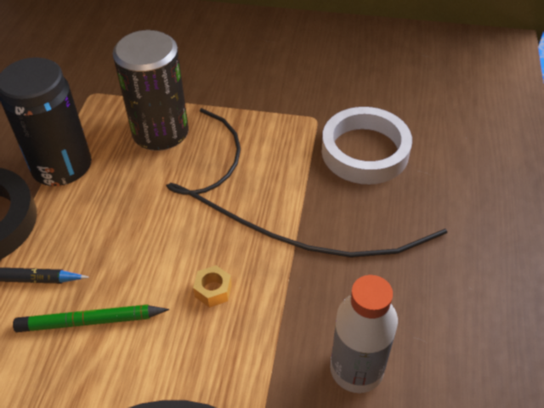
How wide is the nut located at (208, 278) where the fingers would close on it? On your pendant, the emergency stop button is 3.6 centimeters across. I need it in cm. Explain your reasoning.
Depth ≈ 61.5 cm
Edge pixels: (194, 292), (231, 280)
Span in pixels = √((231 − 194)² + (292 − 280)²) = 39 px
Focal length ≈ 660 px
Actual span = depth × span in pixels / focal length = 61.5 × 39 / 660 = 3.6 cm
